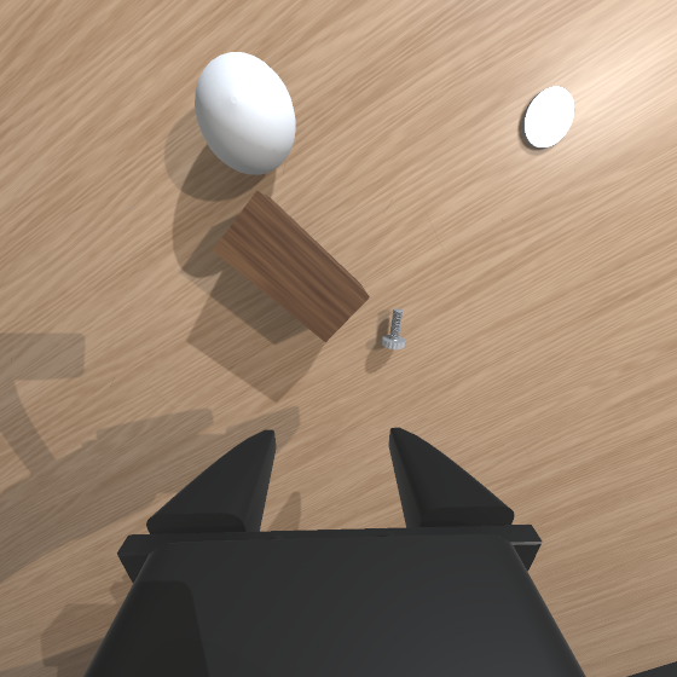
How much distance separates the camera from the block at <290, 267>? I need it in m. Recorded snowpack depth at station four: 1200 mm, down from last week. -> approximately 0.126 m
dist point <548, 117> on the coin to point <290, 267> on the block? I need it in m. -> approximately 0.149 m
